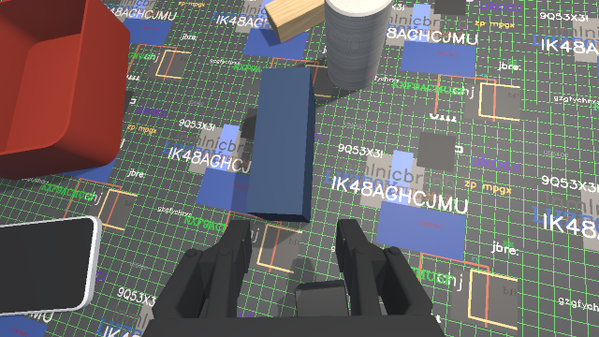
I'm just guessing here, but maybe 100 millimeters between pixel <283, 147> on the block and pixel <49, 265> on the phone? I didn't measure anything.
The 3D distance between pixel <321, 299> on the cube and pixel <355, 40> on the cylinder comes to 173 millimeters.
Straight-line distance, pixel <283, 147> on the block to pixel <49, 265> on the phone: 228 millimeters.
